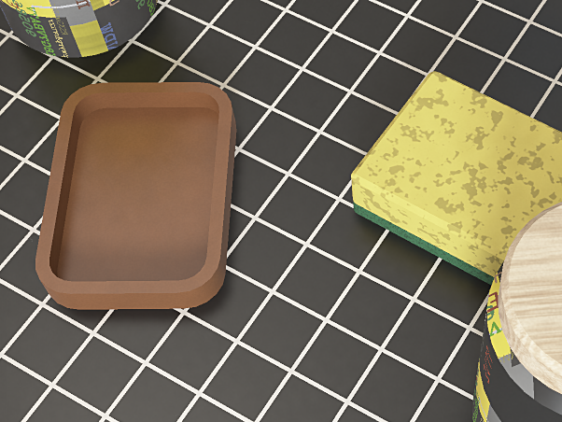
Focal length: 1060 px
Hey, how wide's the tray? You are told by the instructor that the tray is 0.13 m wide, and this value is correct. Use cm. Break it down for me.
Physical span ≈ 13.0 cm, as given
There's nothing to calculate: the width is 13.0 cm.
